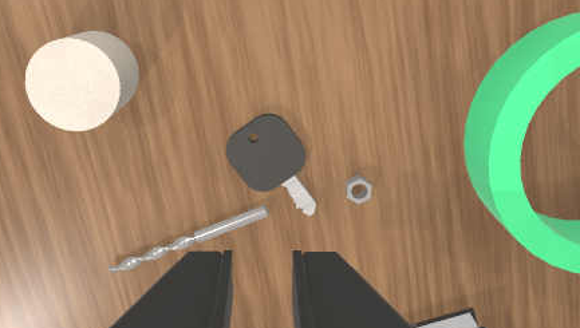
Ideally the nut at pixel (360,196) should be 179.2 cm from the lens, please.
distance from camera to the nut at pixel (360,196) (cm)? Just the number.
21.4
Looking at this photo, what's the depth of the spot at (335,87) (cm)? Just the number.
20
